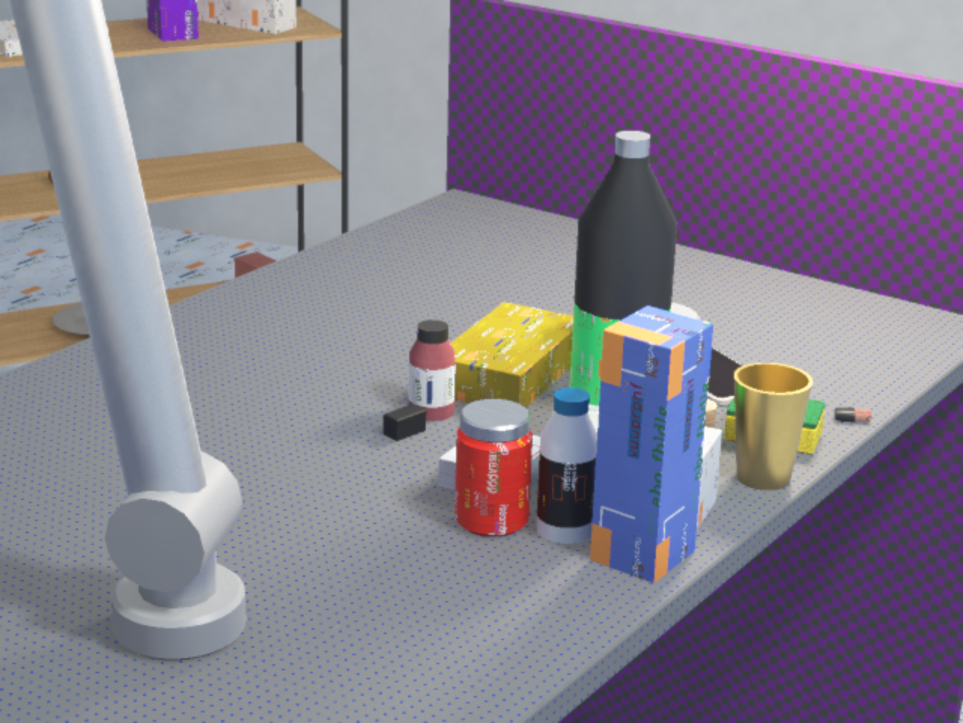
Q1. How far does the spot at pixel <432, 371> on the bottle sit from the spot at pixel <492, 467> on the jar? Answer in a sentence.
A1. I'd say 0.24 m.

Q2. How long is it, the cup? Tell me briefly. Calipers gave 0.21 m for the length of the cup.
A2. 0.21 m.

